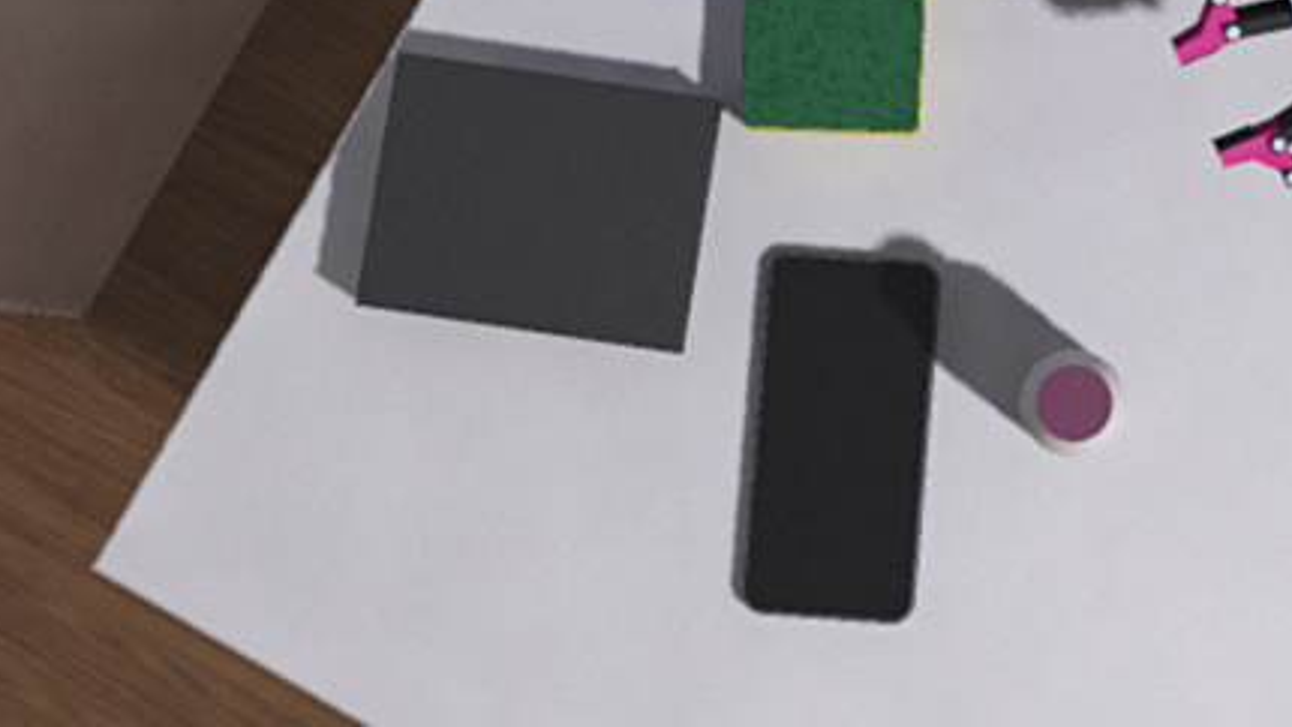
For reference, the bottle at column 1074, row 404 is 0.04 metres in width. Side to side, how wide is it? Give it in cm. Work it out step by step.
Actual size = 4.0 cm (given)
Answer: 4.0 cm
